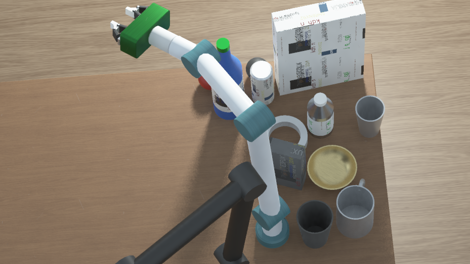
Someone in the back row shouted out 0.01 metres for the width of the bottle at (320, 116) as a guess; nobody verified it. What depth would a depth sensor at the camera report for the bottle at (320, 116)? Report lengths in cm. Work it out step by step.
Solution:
Actual span ≈ 6.0 cm
Endpoints: (307, 115), (333, 115)
Span in the image = 333 - 307 = 26 px
Focal length ≈ 1740 px
Distance from the camera = focal length * actual span / span in the image = 1740 * 6.0 / 26 = 401.5 cm
